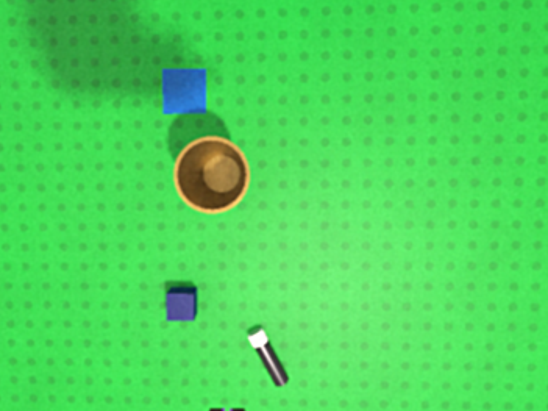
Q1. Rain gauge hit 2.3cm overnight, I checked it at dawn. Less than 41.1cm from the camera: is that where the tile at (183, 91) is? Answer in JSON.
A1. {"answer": false}

